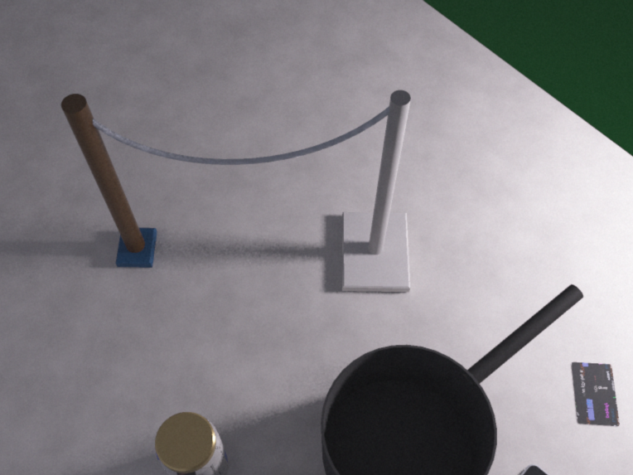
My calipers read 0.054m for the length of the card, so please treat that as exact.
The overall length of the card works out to 0.054m.
